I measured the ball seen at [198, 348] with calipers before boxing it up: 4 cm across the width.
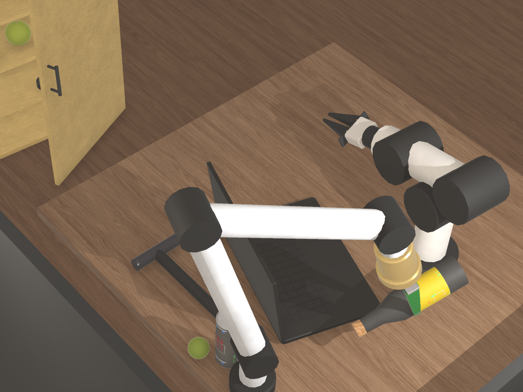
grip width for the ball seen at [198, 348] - 4 cm
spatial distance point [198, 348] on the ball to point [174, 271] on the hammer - 20 cm
